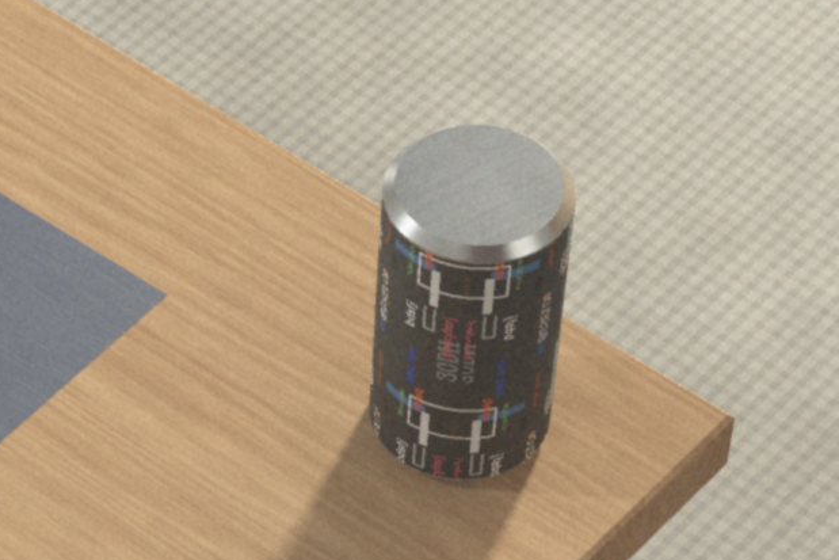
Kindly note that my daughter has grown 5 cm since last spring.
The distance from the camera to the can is 130 cm.
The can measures 6 cm across.
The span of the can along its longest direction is 13 cm.
